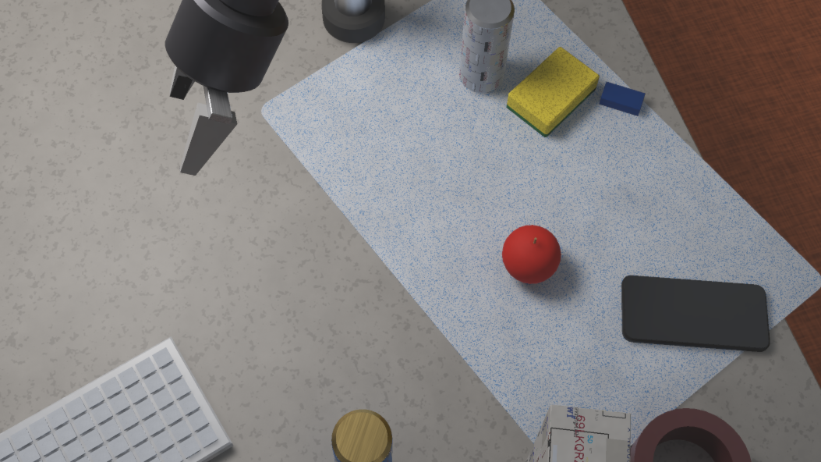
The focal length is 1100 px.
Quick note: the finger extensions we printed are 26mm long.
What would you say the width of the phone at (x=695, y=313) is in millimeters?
Around 73mm across.

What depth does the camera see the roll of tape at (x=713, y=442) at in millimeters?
1067mm from the camera.

